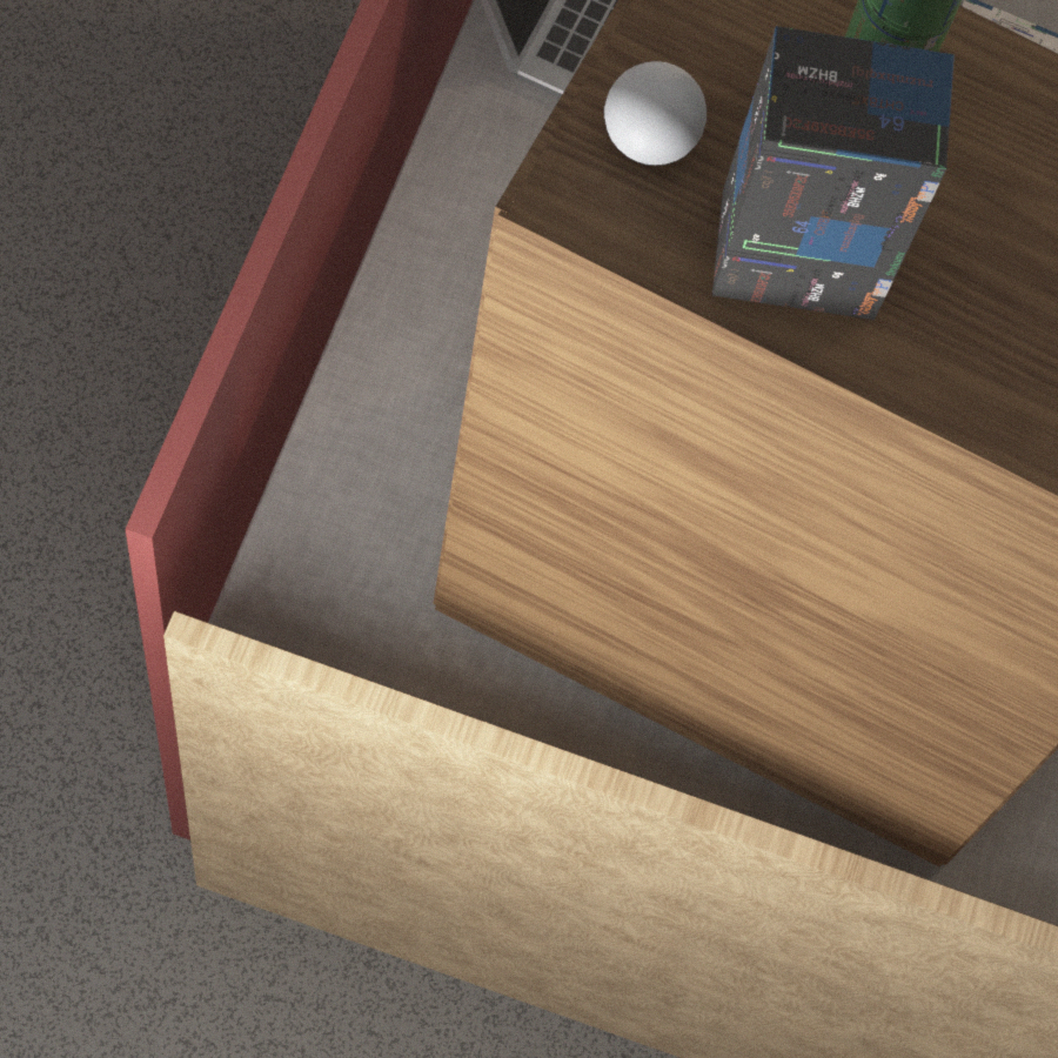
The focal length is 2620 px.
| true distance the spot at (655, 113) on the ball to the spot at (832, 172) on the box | 0.5 feet. |
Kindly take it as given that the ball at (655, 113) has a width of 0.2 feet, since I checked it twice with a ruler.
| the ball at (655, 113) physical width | 0.2 feet. |
